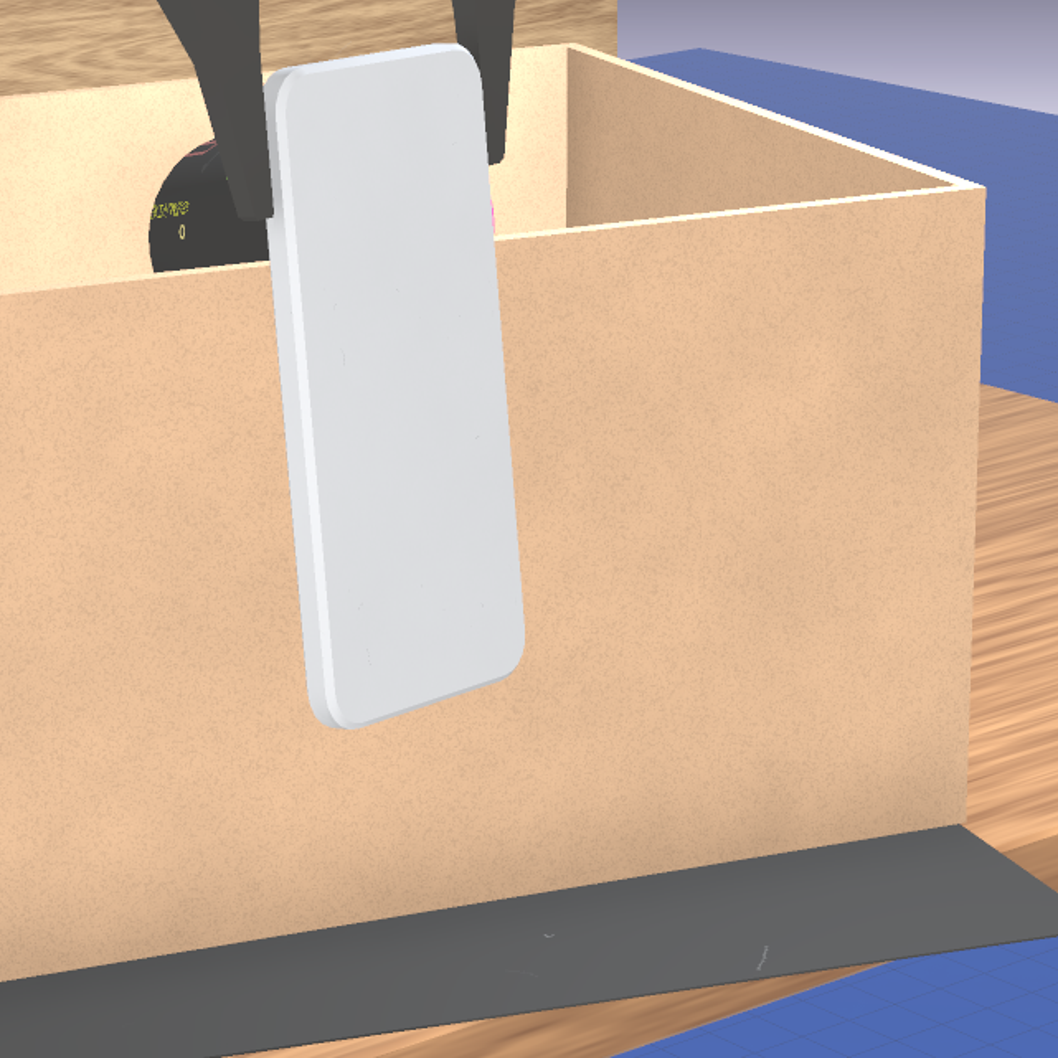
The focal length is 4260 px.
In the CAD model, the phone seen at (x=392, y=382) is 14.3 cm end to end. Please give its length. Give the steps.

Actual size ≈ 14.3 cm (from the question)
No estimate is needed, so the answer is 14.3 cm.
